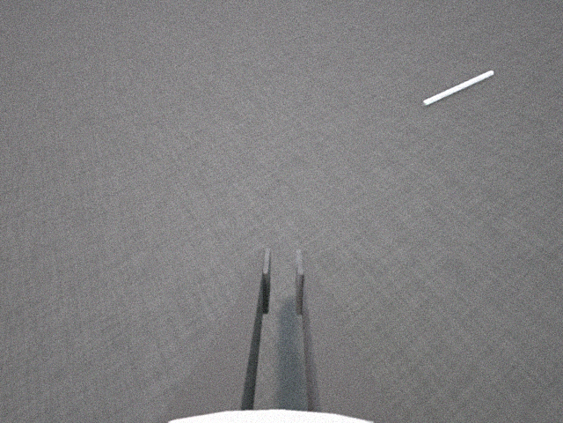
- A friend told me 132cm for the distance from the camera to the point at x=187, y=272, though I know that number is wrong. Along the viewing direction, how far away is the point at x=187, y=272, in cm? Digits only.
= 15.8
